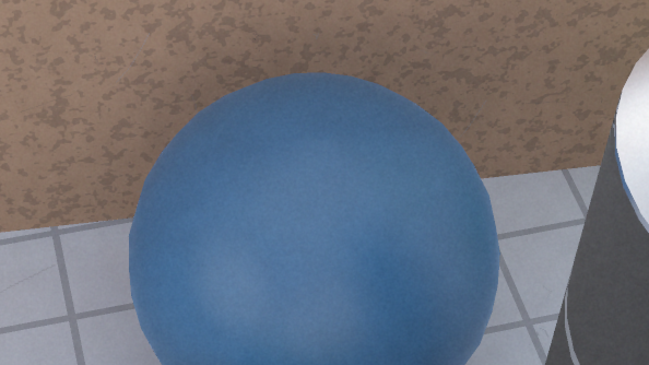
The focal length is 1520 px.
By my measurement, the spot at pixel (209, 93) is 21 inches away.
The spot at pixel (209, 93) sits 21 inches from the camera.
